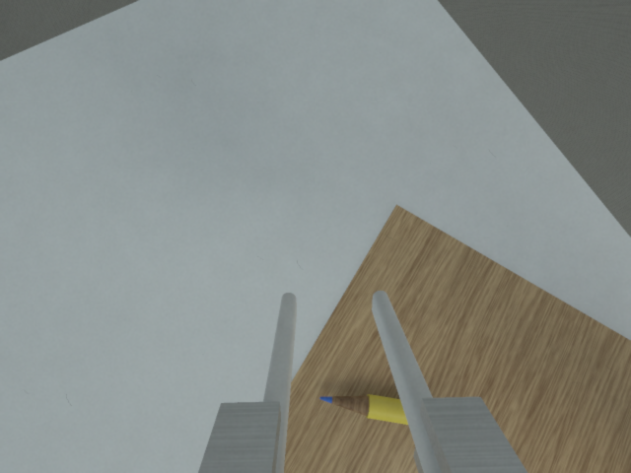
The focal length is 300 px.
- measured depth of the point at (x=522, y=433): 0.248 meters.
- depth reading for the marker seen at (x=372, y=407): 0.235 meters.
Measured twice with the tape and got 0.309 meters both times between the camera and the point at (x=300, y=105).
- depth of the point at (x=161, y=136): 0.3 meters.
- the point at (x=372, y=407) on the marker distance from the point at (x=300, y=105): 0.289 meters.
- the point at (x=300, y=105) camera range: 0.309 meters.
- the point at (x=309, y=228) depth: 0.283 meters.
